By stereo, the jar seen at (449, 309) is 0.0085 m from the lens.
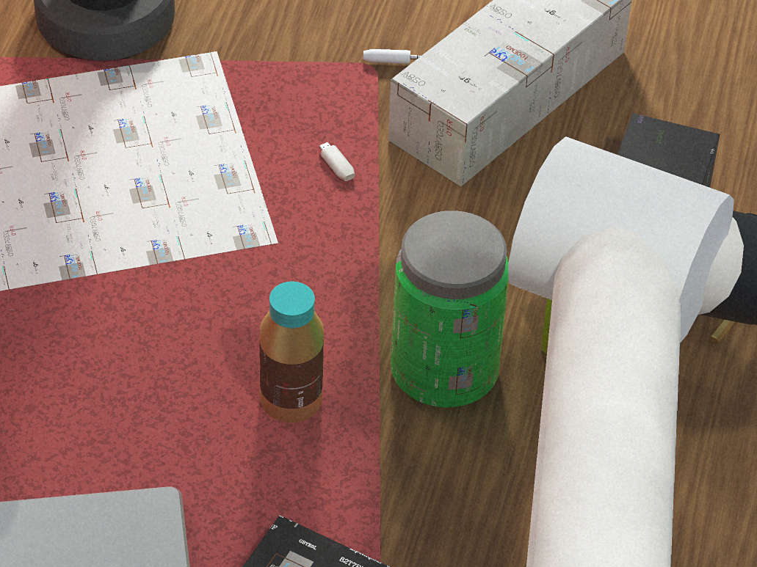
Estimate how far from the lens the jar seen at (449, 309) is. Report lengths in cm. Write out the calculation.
0.0085 m can't be right, so I'll go by the picture.
Actual size ≈ 14.1 cm
Endpoints: (444, 407), (455, 210)
Size in pixels = √((455 - 444)² + (407 - 210)²) = 197 px
Focal length ≈ 2540 px
Depth = focal length × actual size / size in pixels = 2540 × 14.1 / 197 = 181.8 cm
